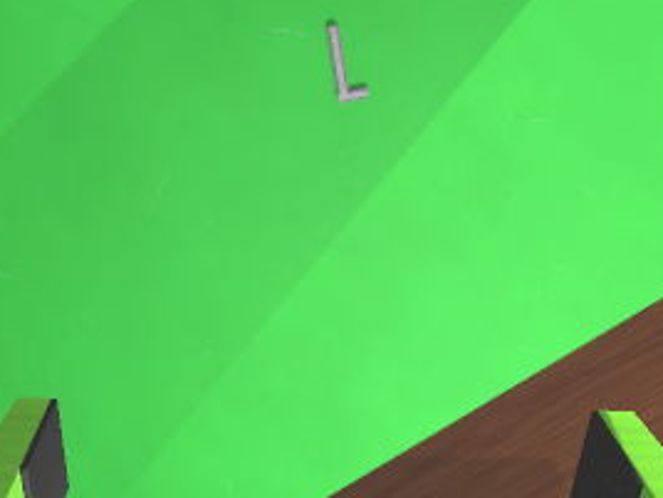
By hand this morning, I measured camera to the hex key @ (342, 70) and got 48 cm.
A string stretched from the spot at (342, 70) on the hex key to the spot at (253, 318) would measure 20.6 cm.
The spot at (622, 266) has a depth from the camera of 52.8 cm.
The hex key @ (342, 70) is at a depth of 48 cm.
